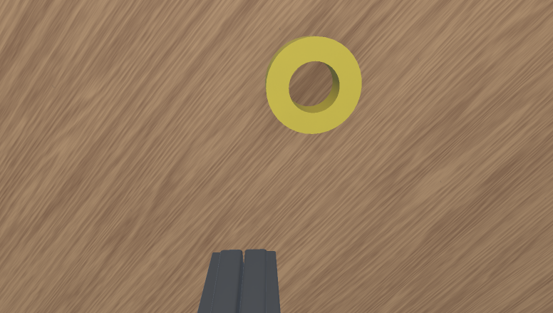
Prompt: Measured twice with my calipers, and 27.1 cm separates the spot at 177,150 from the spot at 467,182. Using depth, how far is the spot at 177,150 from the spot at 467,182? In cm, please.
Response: 27.1

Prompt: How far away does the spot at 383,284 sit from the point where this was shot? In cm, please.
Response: 34.3

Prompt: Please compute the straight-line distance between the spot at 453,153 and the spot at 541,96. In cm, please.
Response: 8.7

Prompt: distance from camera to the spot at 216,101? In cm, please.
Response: 25.8

